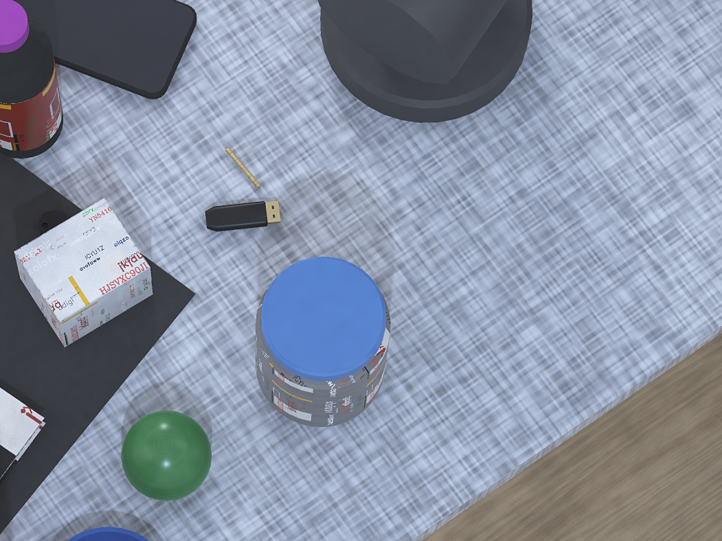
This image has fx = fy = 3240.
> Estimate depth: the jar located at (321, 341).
About 1.96 m from the camera.
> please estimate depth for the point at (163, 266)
That's 2.09 m.
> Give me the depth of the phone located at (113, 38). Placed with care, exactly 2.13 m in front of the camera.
The camera is 2.13 m from the phone located at (113, 38).
